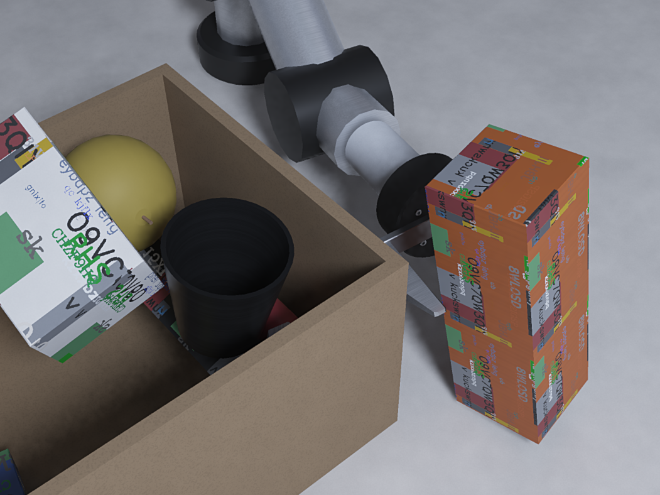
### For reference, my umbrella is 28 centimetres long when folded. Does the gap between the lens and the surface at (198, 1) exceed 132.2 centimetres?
No

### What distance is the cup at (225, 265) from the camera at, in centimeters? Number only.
63.8

